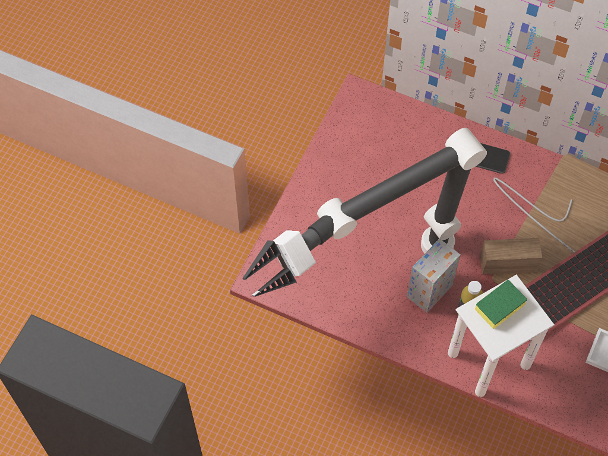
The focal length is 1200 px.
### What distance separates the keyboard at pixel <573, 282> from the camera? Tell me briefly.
Approximately 3 meters.

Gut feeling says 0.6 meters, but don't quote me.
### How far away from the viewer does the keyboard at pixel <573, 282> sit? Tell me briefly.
The keyboard at pixel <573, 282> sits about 3 meters away.

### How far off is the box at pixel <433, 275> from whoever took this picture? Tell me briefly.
Close to 2.8 meters.

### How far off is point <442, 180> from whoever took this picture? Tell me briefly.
It's roughly 3.1 meters from the lens.

